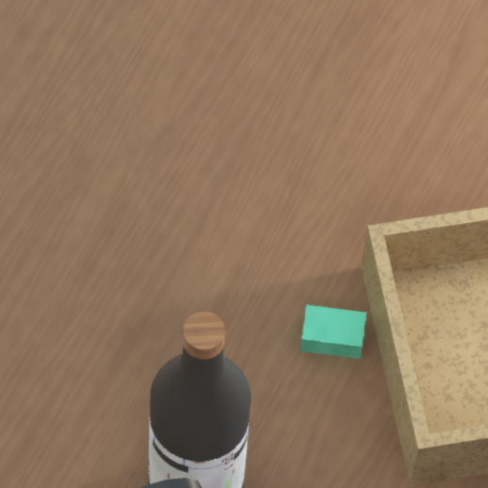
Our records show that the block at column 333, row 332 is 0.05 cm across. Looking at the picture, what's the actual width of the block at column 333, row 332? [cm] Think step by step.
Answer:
0.05 cm can't be right, so I'll go by the picture.
Depth ≈ 250.5 cm
Edge pixels: (304, 328), (362, 335)
Span in the image = √((362 - 304)² + (335 - 328)²) = 58 px
Focal length ≈ 3070 px
Physical span = depth · span in the image / focal length = 250.5 · 58 / 3070 = 4.7 cm
